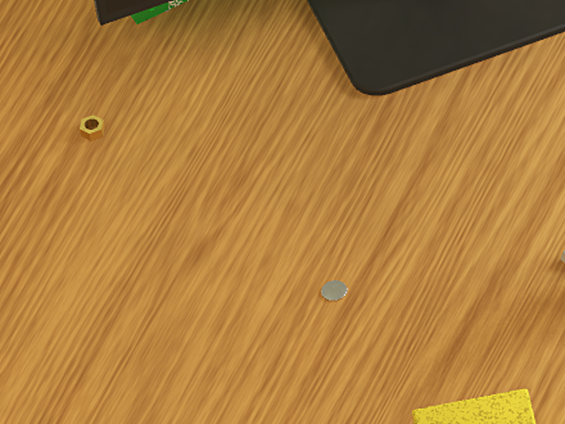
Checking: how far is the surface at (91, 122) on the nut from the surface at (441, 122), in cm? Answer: 30 cm
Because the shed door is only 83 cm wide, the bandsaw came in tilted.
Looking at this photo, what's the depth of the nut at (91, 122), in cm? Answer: 506 cm
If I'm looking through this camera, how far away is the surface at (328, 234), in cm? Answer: 495 cm
